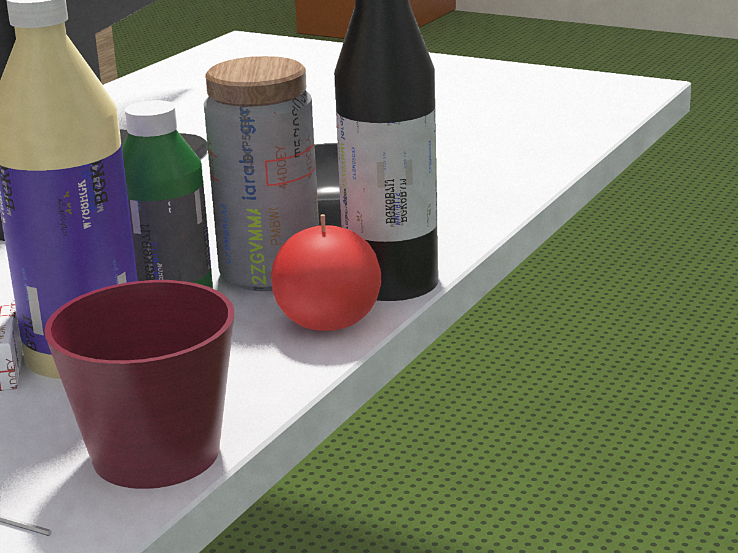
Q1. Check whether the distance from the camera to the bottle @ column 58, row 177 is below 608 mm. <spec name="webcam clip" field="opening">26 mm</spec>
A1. No

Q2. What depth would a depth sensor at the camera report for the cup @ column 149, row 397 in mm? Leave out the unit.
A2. 630

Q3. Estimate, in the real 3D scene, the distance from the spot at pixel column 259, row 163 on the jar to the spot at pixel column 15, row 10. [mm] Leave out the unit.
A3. 180

